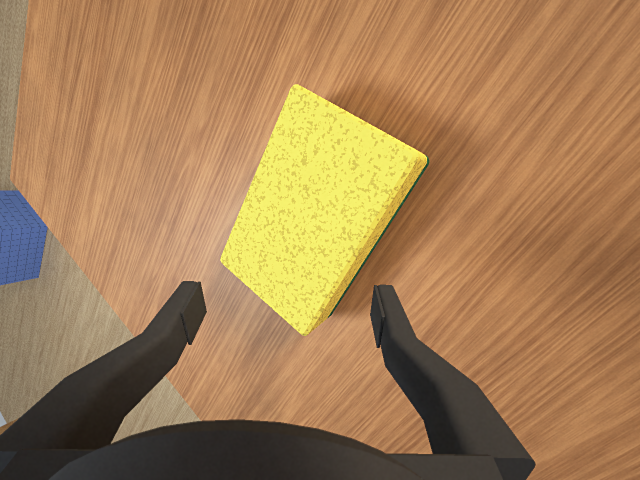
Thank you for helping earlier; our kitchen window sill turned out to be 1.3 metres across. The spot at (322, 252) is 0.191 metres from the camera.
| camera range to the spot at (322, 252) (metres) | 0.191 |
